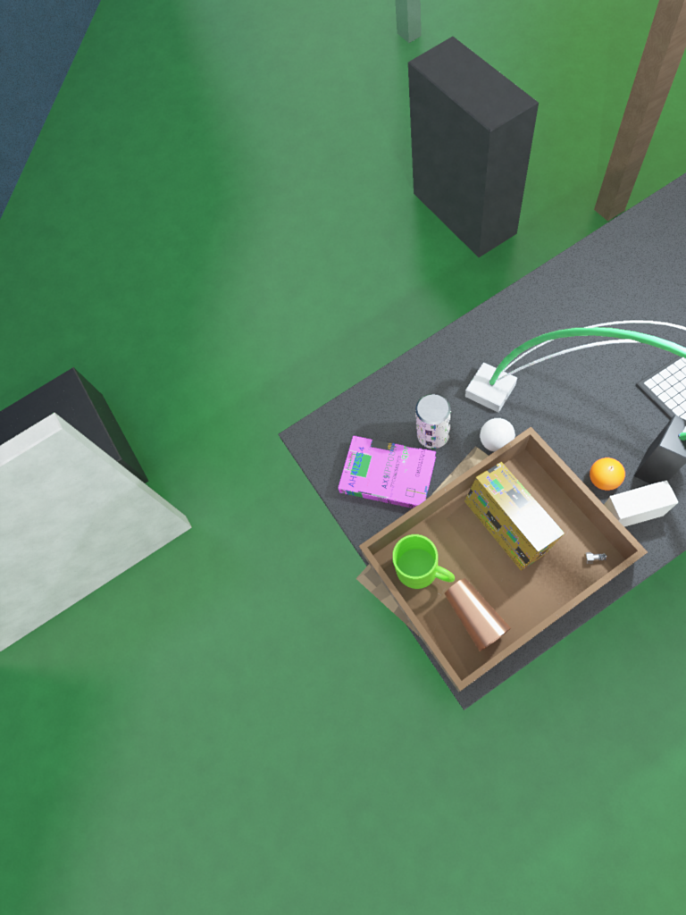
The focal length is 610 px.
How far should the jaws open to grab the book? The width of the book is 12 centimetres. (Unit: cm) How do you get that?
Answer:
Physical size ≈ 12.0 cm (as stated)
There's nothing to calculate: the width is 12.0 cm.
